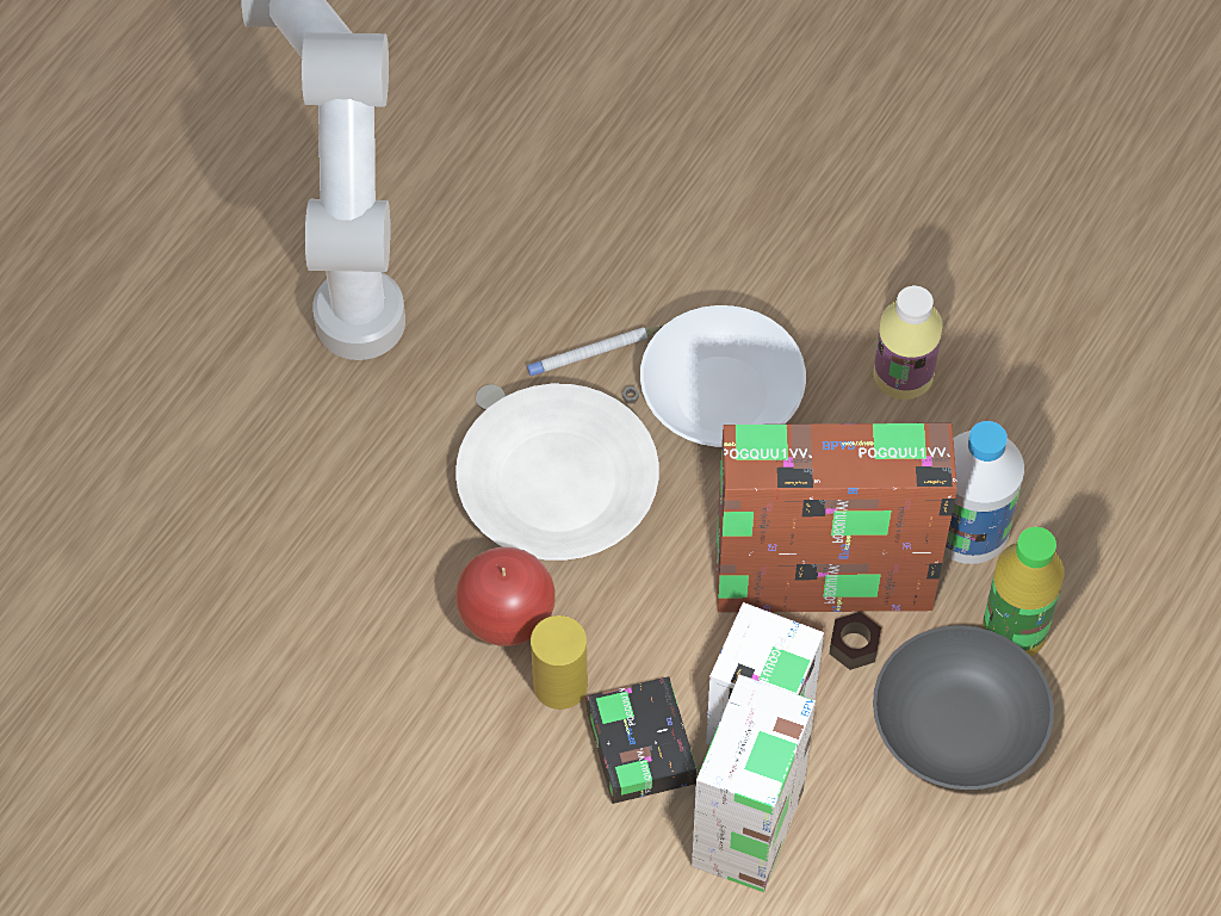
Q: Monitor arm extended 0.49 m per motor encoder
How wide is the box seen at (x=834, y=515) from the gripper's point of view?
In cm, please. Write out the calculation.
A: Distance from the camera ≈ 229.5 cm
Endpoints: (718, 518), (950, 516)
Apparent size = √((950 − 718)² + (518 − 516)²) = 232 px
Focal length ≈ 2940 px
Physical size = distance from the camera × apparent size / focal length = 229.5 × 232 / 2940 = 18.1 cm
